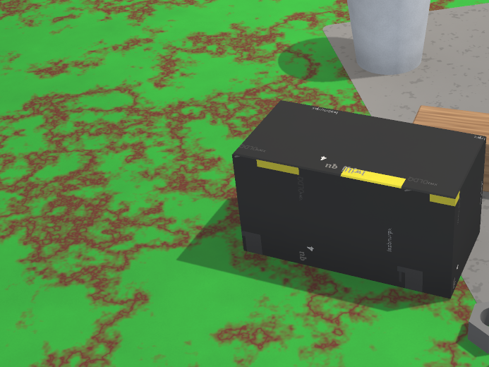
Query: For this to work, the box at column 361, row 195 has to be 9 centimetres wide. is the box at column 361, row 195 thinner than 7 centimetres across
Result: no
